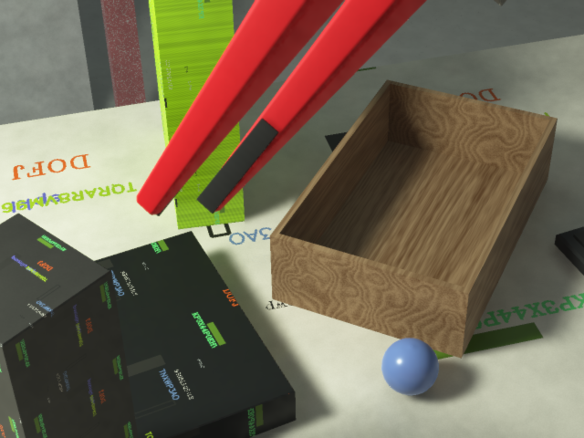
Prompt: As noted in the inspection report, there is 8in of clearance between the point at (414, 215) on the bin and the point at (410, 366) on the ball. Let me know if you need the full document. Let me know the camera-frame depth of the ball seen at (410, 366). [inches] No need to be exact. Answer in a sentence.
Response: The depth of the ball seen at (410, 366) is 29in.

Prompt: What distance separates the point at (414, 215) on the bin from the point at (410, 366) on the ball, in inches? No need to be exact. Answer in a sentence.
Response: In the real scene, the point at (414, 215) on the bin and the point at (410, 366) on the ball are separated by 8in, point to point.

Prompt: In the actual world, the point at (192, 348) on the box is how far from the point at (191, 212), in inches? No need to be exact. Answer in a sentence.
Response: The distance from the point at (192, 348) on the box to the point at (191, 212) is 7in.

